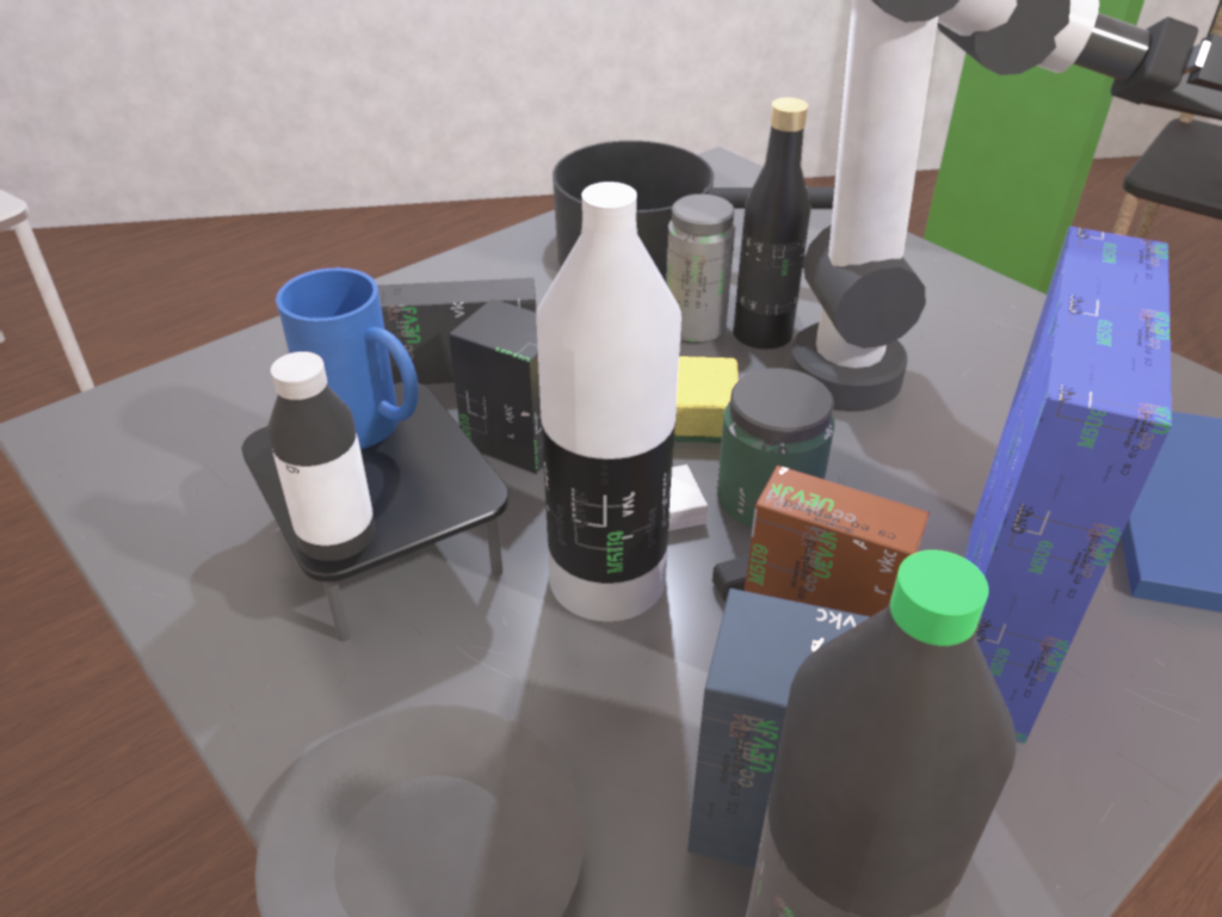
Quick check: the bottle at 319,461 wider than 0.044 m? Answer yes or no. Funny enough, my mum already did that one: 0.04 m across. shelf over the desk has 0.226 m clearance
no
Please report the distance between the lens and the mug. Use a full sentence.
The mug has a depth from the camera of 0.572 m.
